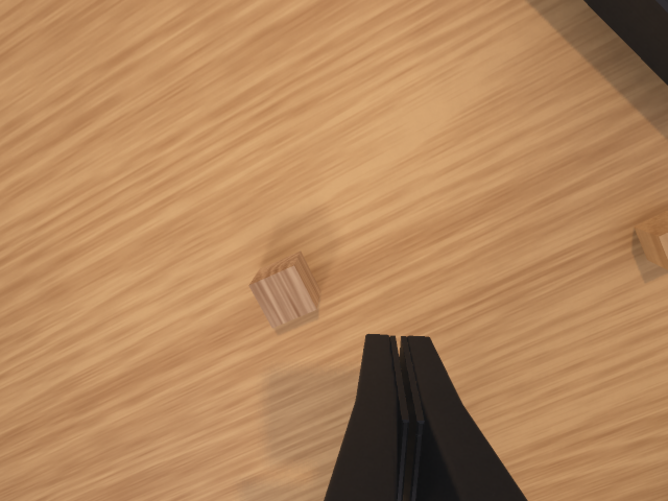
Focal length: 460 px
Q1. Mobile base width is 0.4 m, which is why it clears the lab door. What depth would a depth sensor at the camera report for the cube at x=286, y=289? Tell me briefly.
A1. Around 0.217 m.

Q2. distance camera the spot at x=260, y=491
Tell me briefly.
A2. 0.281 m or so.

